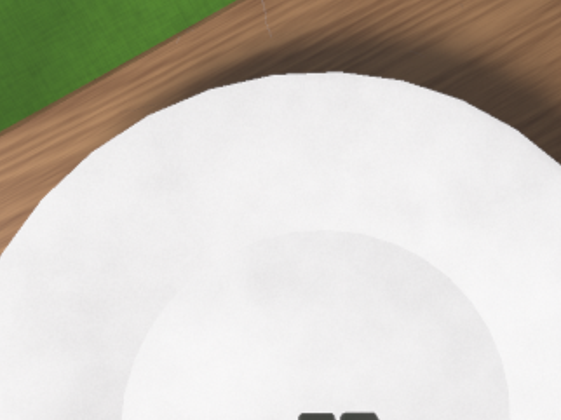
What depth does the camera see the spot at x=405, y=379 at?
Approximately 26.4 cm.
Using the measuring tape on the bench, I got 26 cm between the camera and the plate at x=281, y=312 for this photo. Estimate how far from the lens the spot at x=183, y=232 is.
The camera is 25.1 cm from the spot at x=183, y=232.
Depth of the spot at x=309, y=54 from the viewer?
26.5 cm.
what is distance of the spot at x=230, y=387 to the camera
The camera is 25.8 cm from the spot at x=230, y=387.
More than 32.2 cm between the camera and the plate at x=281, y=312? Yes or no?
no
